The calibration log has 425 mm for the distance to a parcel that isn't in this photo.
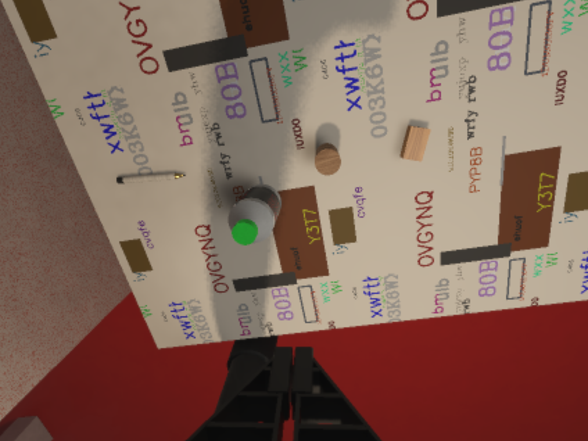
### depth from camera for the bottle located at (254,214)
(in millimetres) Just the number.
391

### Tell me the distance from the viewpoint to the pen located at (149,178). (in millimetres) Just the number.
486

